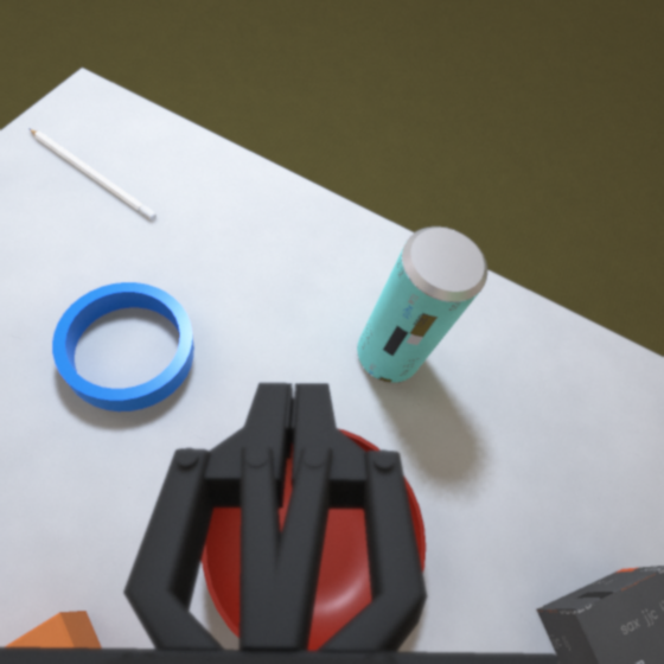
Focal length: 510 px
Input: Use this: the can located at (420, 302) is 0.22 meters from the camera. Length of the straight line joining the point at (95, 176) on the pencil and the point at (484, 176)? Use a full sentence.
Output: The point at (95, 176) on the pencil and the point at (484, 176) are 0.868 meters apart.
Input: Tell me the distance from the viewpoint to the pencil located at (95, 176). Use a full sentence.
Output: The pencil located at (95, 176) sits 0.322 meters from the camera.
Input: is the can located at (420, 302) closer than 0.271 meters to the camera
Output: Yes.
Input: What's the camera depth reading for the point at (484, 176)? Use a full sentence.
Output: The point at (484, 176) has a depth from the camera of 1.031 meters.
